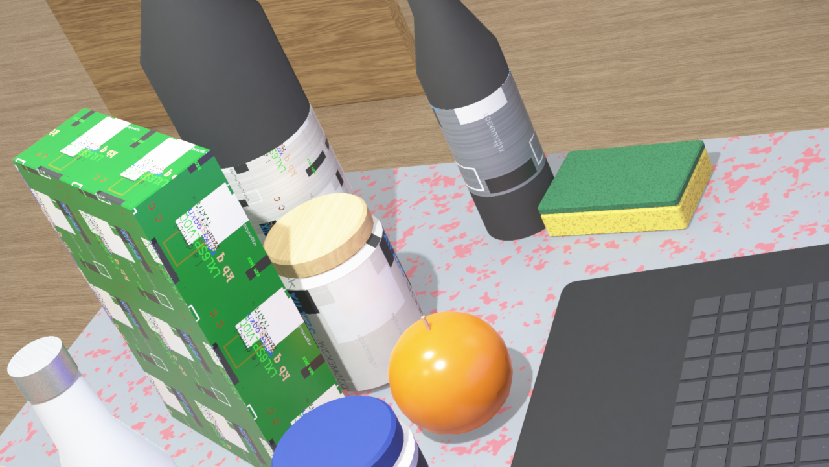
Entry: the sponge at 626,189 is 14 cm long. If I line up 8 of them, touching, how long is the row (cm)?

112

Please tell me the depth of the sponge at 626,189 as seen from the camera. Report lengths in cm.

137

